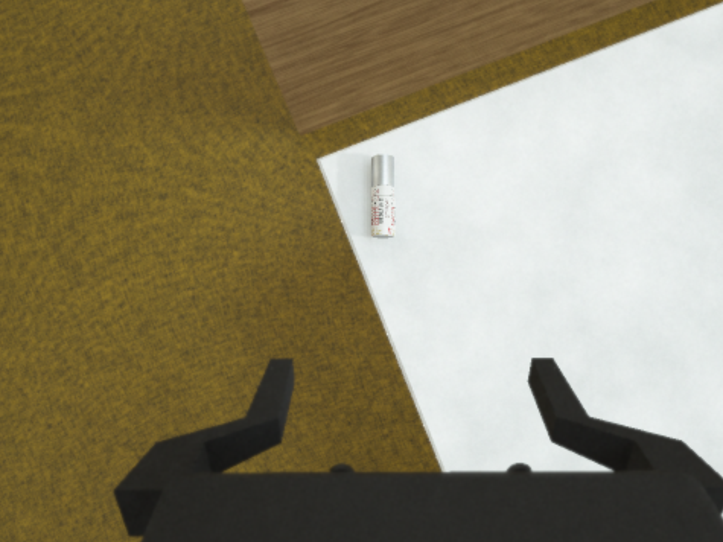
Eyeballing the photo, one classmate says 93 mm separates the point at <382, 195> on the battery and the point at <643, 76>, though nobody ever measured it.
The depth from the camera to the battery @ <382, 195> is 302 mm.
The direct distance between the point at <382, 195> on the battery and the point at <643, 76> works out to 192 mm.
